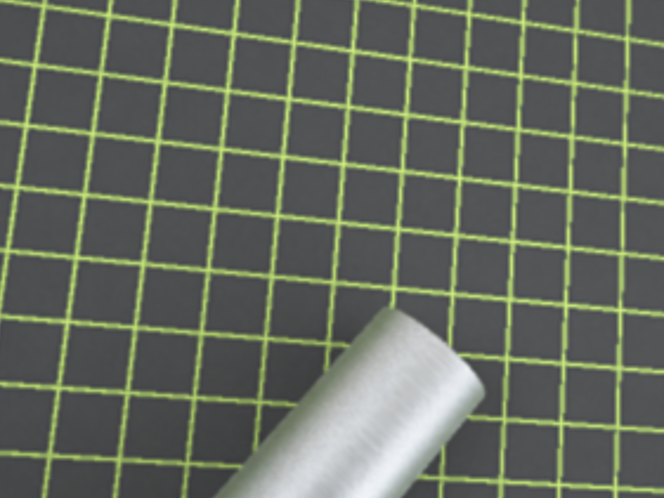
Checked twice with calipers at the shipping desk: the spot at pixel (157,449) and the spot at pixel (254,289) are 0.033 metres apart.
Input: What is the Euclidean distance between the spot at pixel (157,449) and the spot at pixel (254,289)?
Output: 0.033 metres
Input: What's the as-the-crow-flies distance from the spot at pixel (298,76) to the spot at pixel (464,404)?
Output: 0.071 metres
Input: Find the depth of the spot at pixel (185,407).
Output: 0.169 metres
